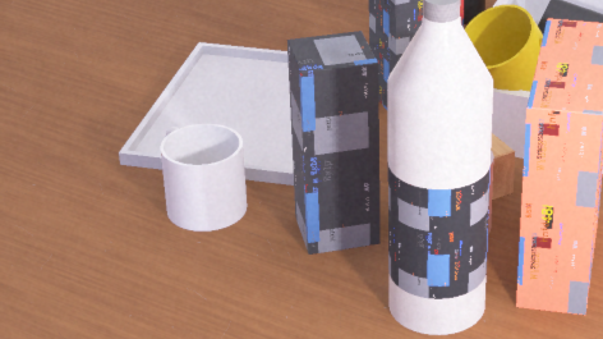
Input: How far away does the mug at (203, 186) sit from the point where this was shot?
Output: 137.2 cm
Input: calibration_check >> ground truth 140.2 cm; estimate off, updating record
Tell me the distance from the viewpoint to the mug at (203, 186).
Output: 140.2 cm
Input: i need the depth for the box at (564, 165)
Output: 123.6 cm
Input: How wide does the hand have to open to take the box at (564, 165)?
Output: 6.7 cm
